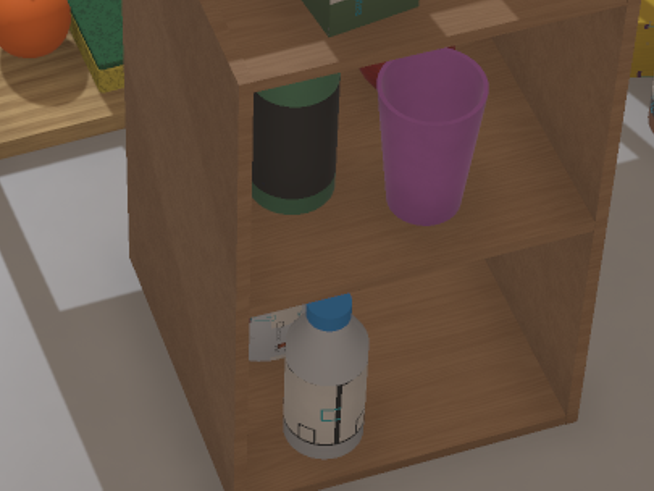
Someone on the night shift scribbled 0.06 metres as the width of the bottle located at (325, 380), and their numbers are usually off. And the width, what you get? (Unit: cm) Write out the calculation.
Depth: about 190.6 cm
Endpoints: (285, 373), (366, 378)
Size in pixels = sqrt((366 - 285)^2 + (378 - 373)^2) = 81 px
Focal length: about 2870 px
Physical size = depth * size in pixels / focal length = 190.6 * 81 / 2870 = 5.4 cm
